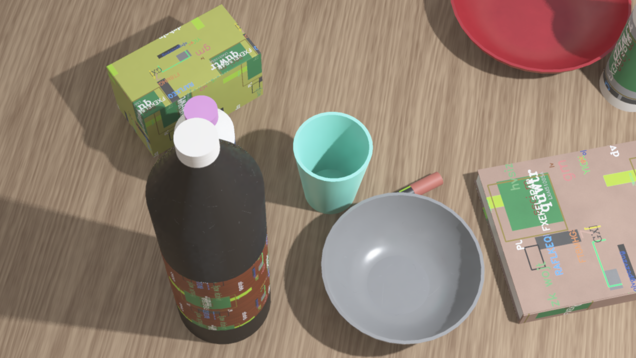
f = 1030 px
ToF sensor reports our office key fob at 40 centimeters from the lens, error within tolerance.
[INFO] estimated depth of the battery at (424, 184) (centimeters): 101.2
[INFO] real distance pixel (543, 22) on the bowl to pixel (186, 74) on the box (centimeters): 39.9
